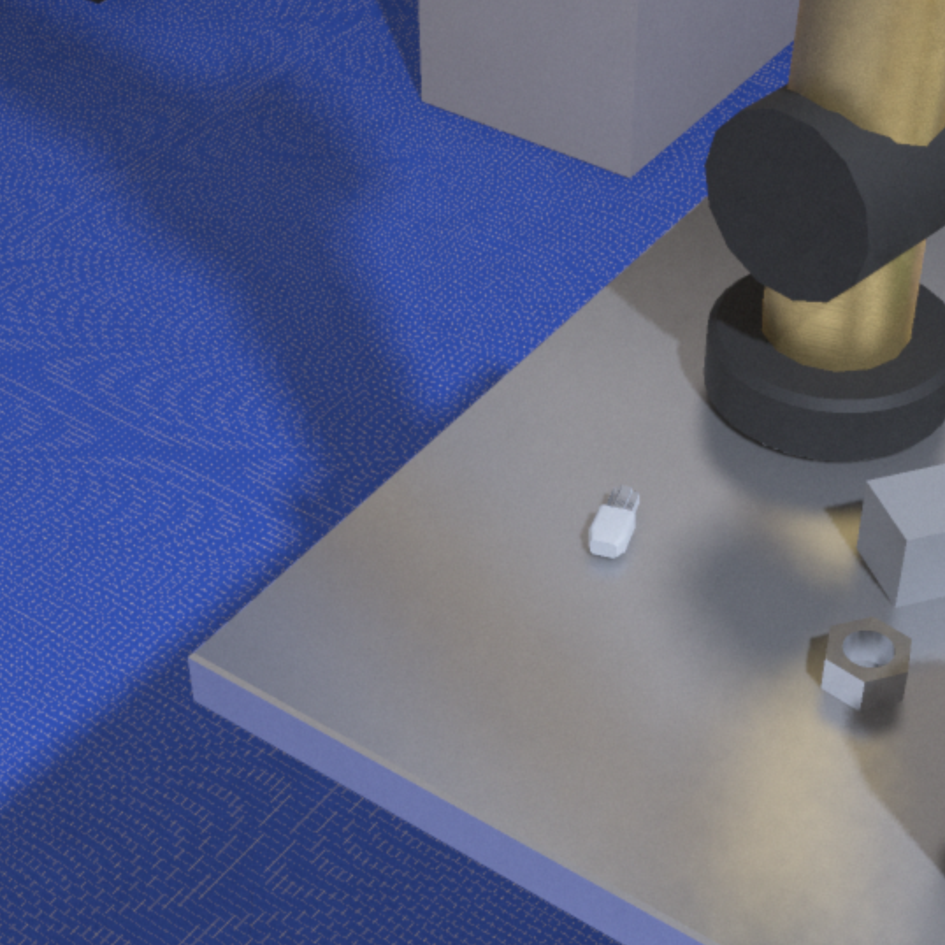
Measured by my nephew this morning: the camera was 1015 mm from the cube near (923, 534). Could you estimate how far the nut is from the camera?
1011 mm from the camera.
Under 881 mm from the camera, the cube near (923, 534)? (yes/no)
No.
